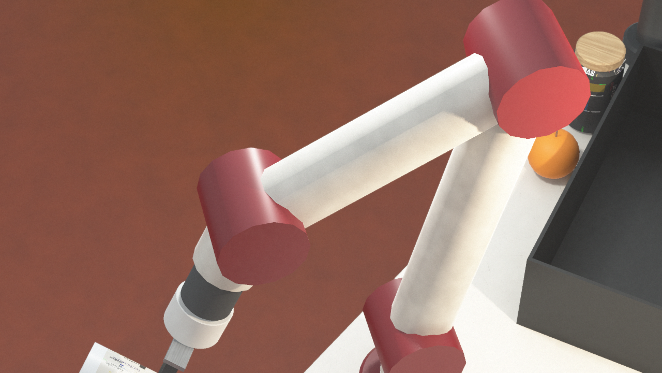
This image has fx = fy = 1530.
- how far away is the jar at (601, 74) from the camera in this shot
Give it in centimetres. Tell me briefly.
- 193 cm from the camera.
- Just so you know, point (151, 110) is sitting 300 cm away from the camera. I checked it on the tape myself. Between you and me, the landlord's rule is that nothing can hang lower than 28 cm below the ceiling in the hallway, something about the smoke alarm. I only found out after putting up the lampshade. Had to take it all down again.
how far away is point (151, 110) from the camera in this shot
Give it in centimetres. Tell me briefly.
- 300 cm.
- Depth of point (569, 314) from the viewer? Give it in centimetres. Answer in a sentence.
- It's 175 cm away.
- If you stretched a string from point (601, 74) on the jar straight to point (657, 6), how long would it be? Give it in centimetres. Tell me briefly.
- 16 cm
